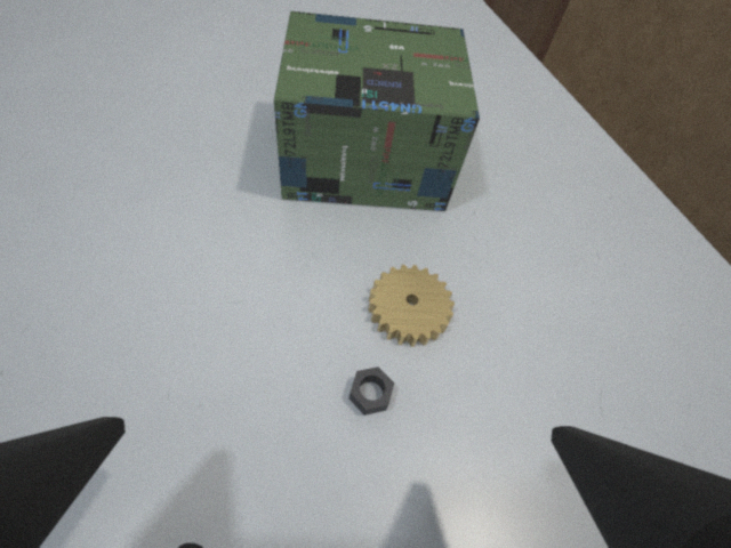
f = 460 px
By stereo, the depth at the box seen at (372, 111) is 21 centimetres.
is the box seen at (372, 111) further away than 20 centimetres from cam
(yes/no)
Yes.
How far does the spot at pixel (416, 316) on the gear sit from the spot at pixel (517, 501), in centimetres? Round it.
9 centimetres.
